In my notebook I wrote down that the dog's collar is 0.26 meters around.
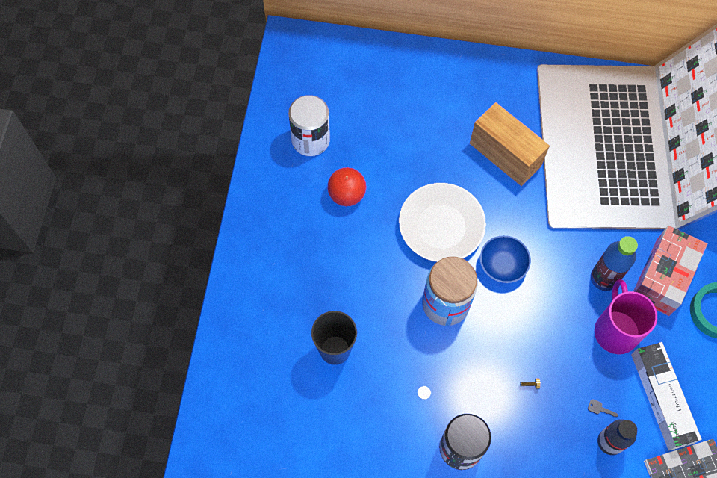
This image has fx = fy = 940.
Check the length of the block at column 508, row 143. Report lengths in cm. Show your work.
Depth ≈ 174.3 cm
Edge pixels: (478, 119), (538, 168)
Size in the image = √((538 - 478)² + (168 - 119)²) = 77 px
True size = depth × size in the image / focal length = 174.3 × 77 / 940 = 14.3 cm
